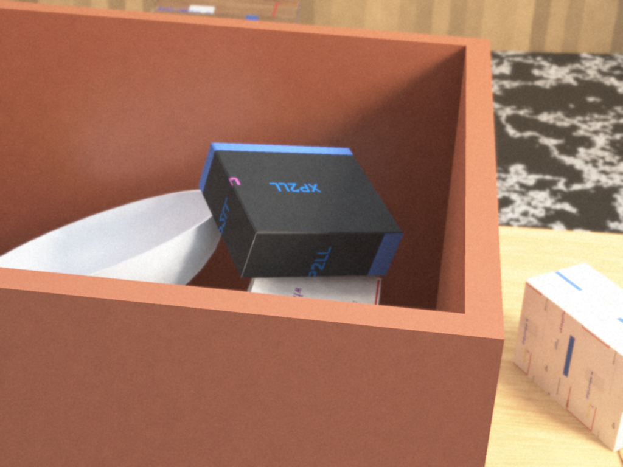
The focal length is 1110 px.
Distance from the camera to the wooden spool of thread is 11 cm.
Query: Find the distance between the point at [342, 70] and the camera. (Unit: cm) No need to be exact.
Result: about 64 cm
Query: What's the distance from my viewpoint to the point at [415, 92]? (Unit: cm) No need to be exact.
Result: about 64 cm
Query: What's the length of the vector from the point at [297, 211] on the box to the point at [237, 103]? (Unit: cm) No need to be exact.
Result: about 13 cm
